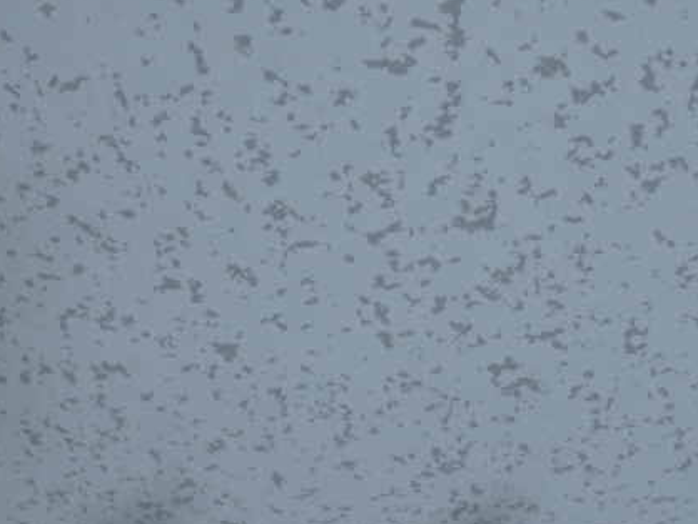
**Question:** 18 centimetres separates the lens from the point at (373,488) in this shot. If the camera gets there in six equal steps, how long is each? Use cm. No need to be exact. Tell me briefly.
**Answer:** It works out to 3 centimetres.

